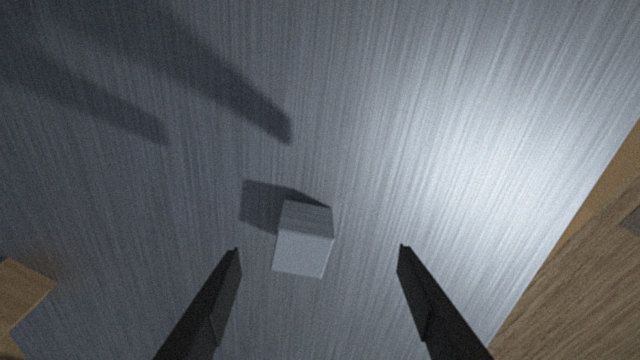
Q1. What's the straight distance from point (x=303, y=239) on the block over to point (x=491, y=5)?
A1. Around 15 centimetres.

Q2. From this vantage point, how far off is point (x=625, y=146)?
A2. Around 16.3 centimetres.

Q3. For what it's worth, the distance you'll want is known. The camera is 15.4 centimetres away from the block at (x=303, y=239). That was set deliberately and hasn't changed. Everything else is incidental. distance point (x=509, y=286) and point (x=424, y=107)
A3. Around 16.8 centimetres.

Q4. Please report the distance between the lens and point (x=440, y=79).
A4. Around 14.5 centimetres.

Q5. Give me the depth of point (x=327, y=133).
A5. Around 15.9 centimetres.

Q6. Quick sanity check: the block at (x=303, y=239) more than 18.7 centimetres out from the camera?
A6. No.

